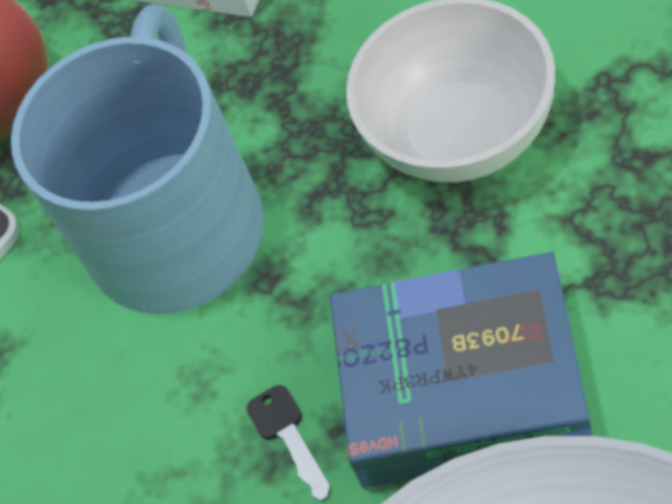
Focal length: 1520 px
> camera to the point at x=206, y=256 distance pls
Approx. 59.3 cm.
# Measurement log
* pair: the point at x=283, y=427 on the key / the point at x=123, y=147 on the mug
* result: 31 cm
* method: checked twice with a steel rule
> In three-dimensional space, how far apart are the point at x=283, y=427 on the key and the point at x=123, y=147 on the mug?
31 cm.
